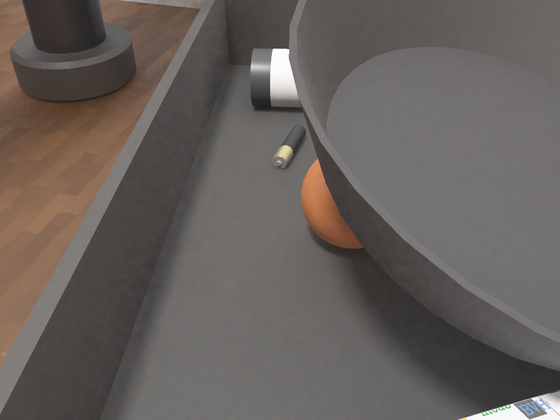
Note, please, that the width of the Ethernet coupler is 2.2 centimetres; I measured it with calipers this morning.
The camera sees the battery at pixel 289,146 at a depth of 38.6 centimetres.
